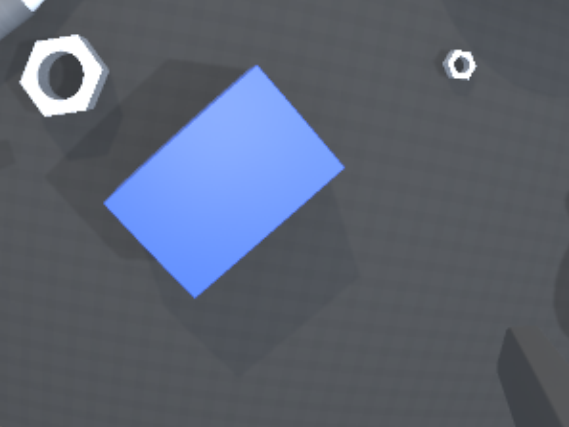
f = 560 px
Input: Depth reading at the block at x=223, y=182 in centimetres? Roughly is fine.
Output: About 21 cm
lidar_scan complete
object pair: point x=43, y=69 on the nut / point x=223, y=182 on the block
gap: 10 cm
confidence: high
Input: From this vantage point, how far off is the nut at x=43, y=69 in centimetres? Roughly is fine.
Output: About 23 cm
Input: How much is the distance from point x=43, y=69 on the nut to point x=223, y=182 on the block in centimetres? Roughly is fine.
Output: 10 cm
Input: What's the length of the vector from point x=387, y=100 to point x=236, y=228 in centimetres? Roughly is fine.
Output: About 10 cm
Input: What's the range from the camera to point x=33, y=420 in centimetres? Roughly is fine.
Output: About 27 cm
